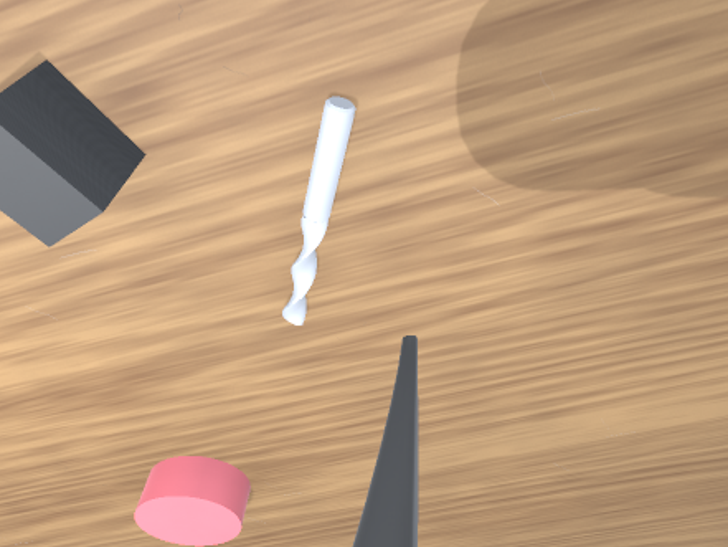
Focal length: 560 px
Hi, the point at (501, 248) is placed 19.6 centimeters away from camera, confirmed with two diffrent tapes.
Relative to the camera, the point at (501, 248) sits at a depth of 19.6 centimeters.
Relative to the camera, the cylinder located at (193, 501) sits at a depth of 28 centimeters.
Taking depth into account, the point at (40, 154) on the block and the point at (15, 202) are 1.8 centimeters apart.
